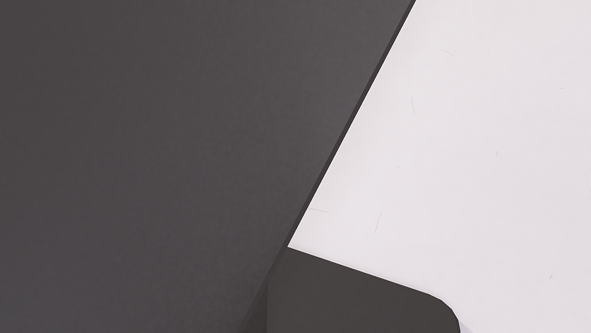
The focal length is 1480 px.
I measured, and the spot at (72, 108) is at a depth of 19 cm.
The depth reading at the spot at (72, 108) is 19 cm.
